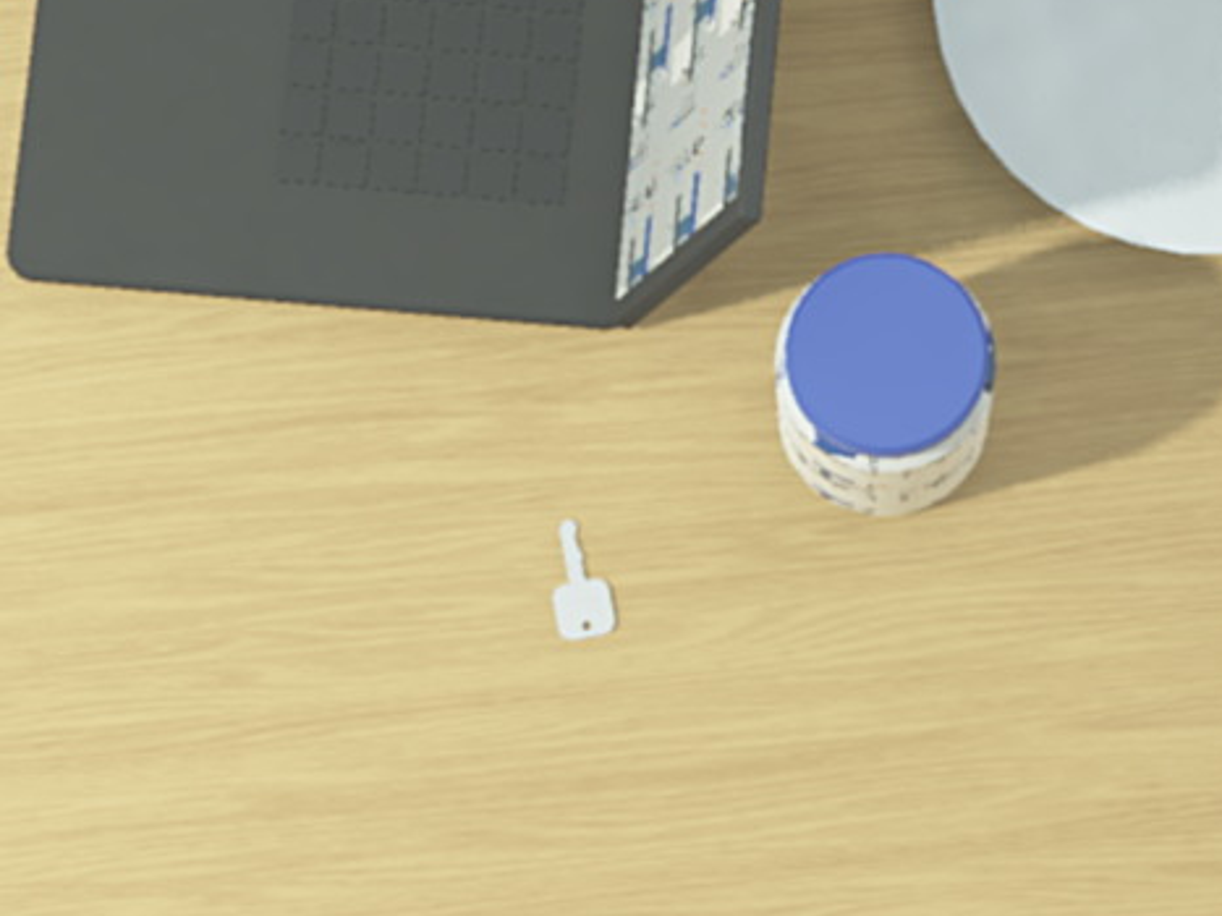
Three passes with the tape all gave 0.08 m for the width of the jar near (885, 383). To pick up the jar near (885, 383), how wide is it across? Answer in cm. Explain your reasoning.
True size = 8.0 cm (your figure)
There's nothing to calculate: the width is 8.0 cm.
